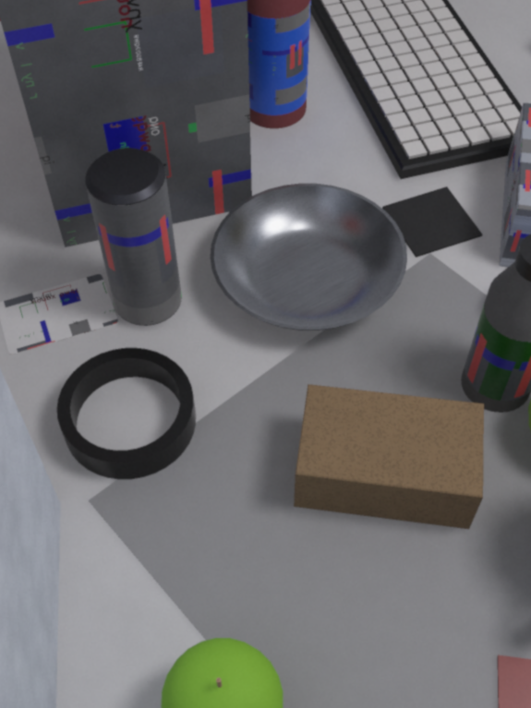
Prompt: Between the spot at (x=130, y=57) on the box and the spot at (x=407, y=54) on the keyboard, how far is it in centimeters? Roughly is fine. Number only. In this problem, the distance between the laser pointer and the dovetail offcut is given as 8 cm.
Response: 33

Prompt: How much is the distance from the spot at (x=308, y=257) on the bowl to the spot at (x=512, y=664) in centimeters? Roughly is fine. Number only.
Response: 34

